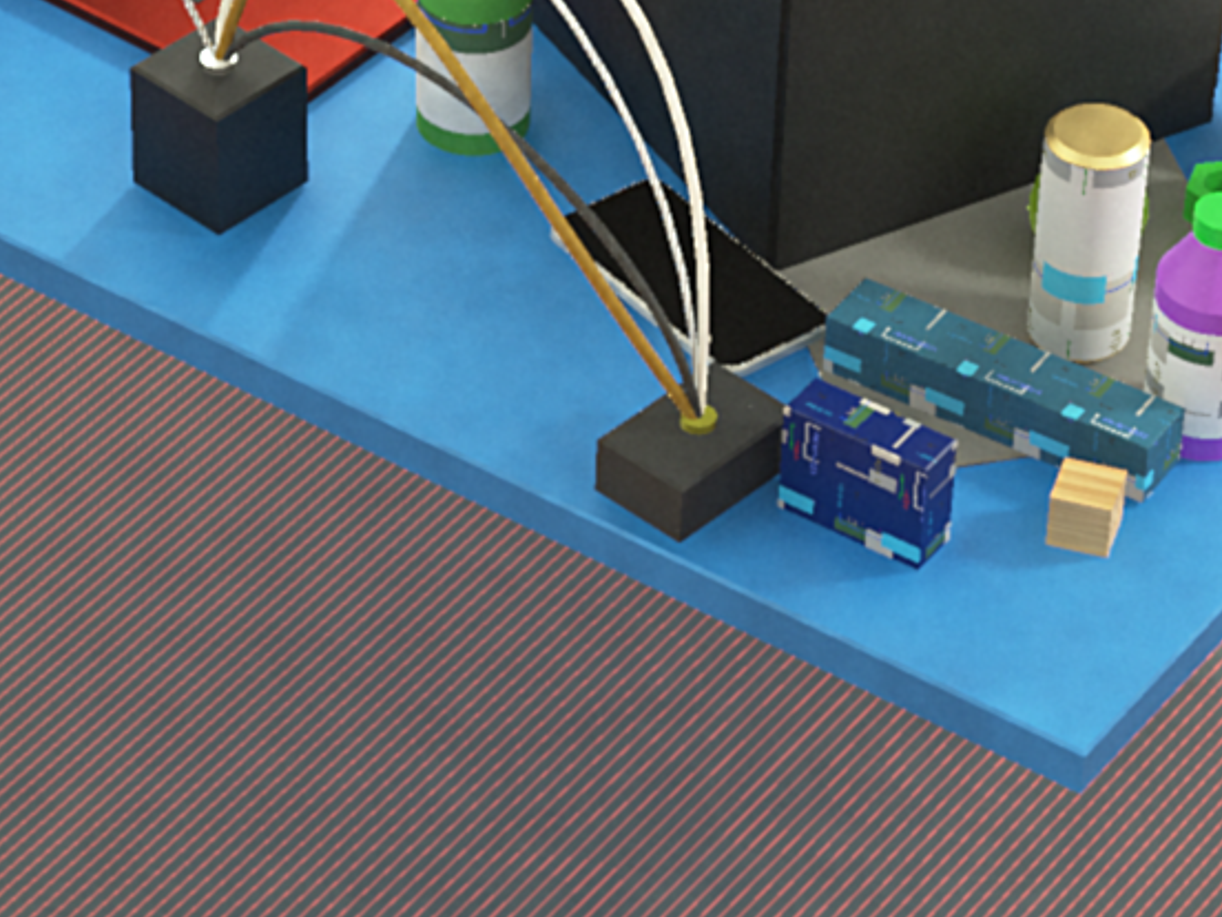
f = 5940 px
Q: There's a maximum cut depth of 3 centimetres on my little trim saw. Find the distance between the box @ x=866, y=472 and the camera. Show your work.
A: Physical span ≈ 9.2 cm
Endpoints: (782, 436), (950, 510)
Apparent span = √((950 - 782)² + (510 - 436)²) = 184 px
Depth = focal length · physical span / apparent span = 5940 · 9.2 / 184 = 297.0 cm
